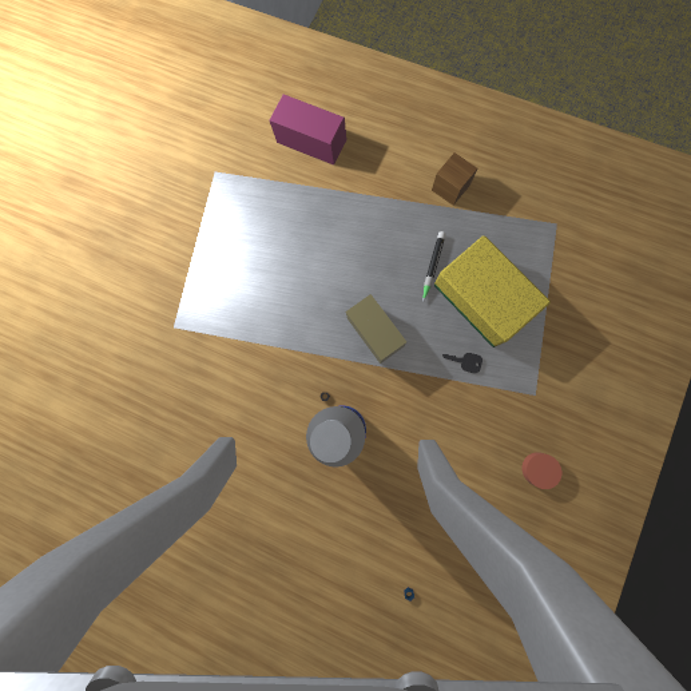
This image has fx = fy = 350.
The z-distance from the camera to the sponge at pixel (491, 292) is 36 centimeters.
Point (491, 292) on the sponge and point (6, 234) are 58 centimeters apart.
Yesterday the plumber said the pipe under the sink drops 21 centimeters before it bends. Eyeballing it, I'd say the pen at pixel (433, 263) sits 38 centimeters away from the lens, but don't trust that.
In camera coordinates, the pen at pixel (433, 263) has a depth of 40 centimeters.
